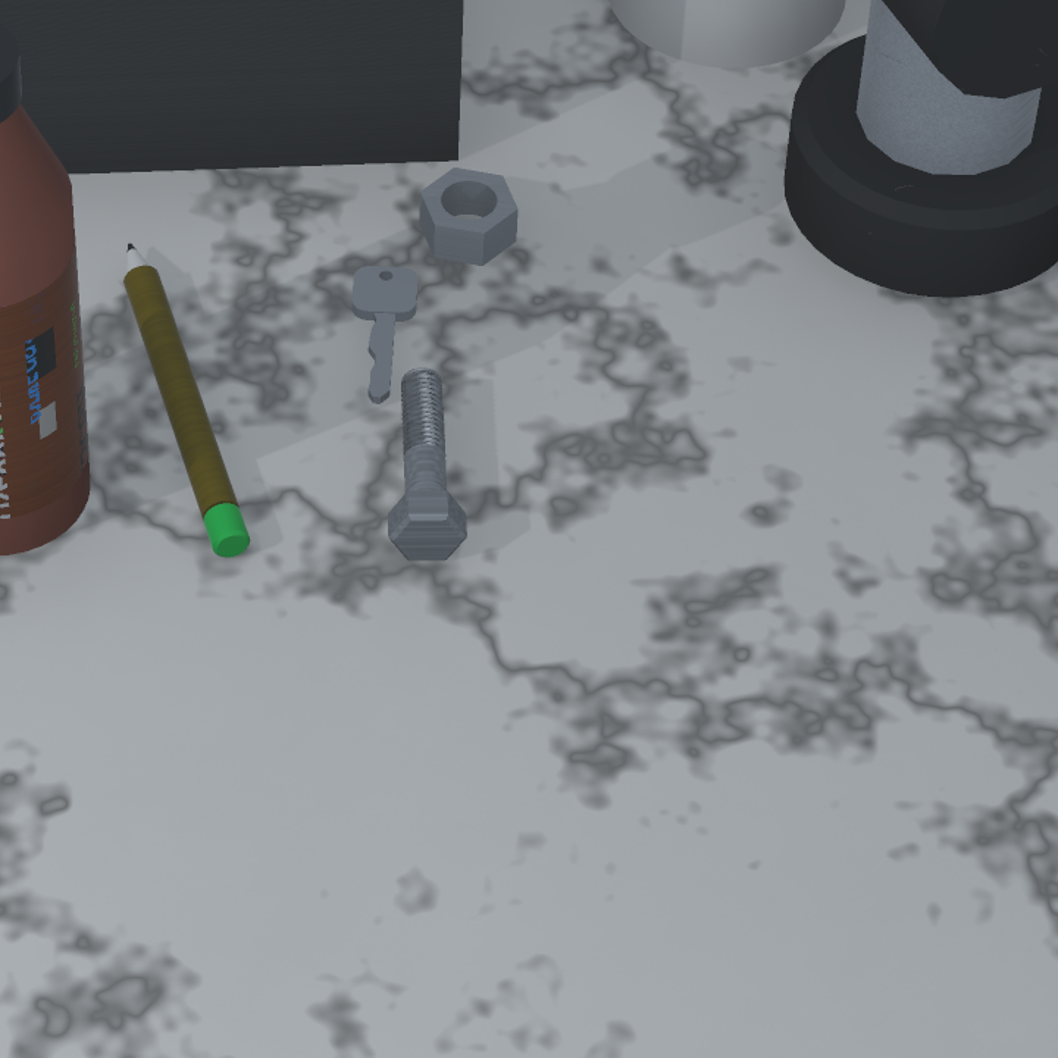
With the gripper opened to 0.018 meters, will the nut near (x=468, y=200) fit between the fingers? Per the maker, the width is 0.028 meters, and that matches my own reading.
No

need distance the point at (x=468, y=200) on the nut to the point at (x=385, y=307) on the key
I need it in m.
0.05 meters

